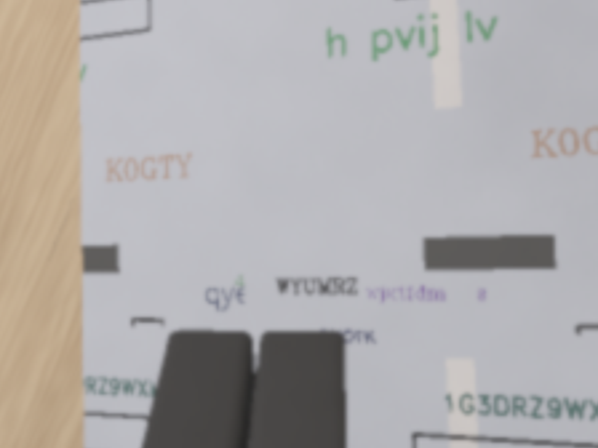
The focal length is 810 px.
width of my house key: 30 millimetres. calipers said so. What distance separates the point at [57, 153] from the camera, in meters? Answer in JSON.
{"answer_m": 0.207}
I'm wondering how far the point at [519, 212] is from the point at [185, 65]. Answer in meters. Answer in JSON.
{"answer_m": 0.085}
